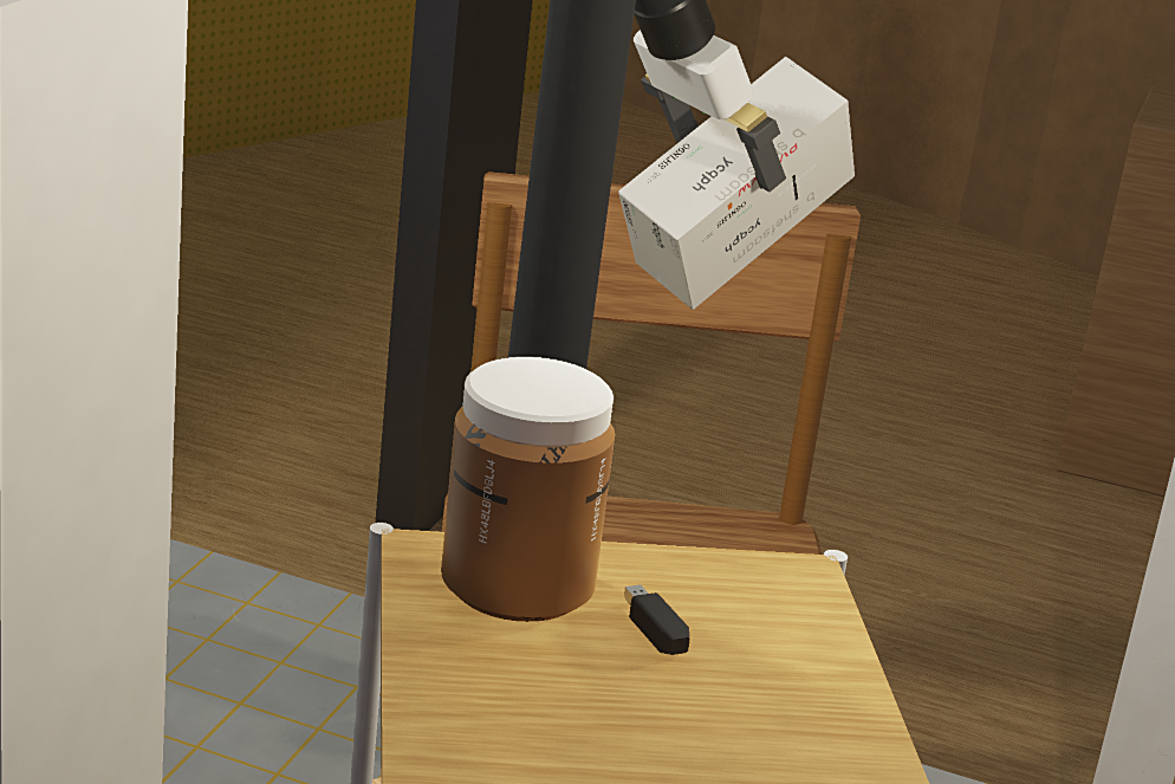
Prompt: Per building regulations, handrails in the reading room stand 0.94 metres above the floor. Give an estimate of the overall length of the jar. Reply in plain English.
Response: Around 0.118 metres long.

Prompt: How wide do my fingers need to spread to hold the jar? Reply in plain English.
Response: 0.069 metres

